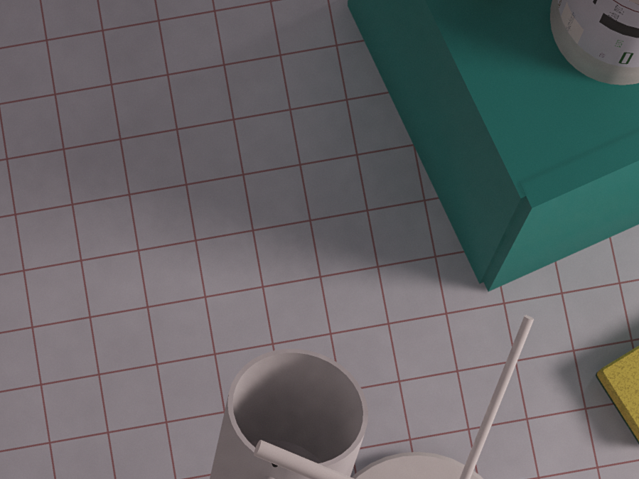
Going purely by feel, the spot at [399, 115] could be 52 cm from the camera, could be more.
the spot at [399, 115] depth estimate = 152.1 cm
